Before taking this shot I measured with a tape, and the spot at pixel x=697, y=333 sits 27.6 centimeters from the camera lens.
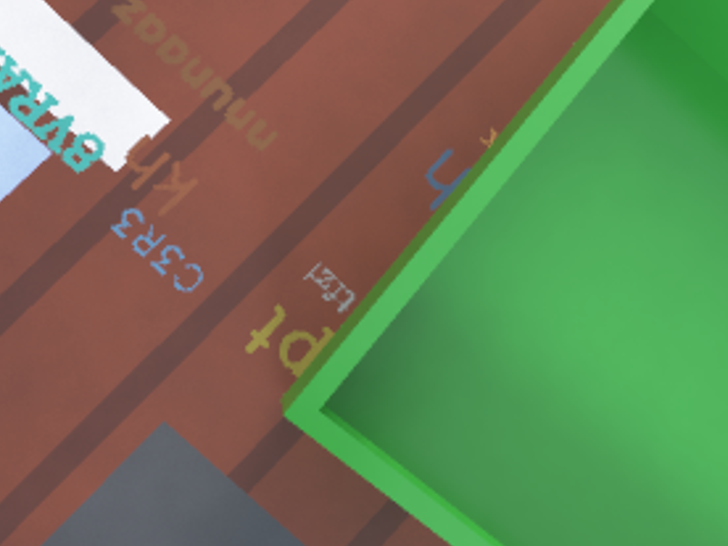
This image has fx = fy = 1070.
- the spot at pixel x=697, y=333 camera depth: 27.6 centimeters.
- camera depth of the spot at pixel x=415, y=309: 27 centimeters.
